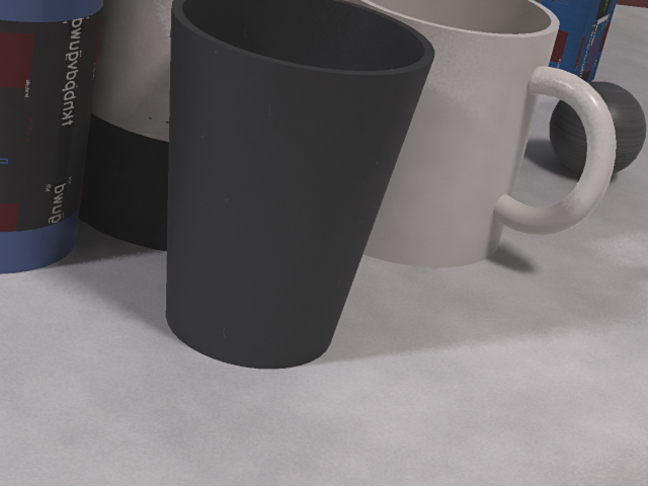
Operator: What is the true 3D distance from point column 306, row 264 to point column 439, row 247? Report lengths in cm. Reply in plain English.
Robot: As the crow flies, point column 306, row 264 to point column 439, row 247 is 11 cm.
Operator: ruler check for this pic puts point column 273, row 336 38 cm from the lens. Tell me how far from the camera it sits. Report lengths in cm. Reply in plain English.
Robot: The camera depth at point column 273, row 336 is 38 cm.
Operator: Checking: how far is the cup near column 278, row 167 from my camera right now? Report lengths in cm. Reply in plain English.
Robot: The cup near column 278, row 167 sits 34.8 cm from the camera.
